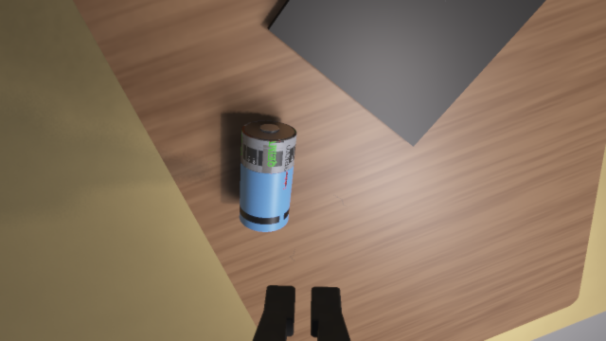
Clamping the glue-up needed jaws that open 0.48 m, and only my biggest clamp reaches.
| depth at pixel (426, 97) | 0.19 m |
